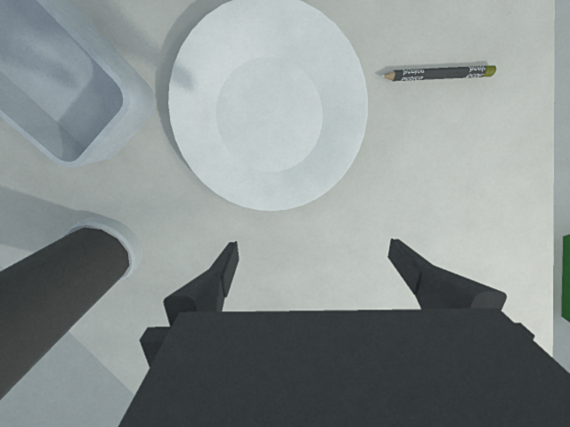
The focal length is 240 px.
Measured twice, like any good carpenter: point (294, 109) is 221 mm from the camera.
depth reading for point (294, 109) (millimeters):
221
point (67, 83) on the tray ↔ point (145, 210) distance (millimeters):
131
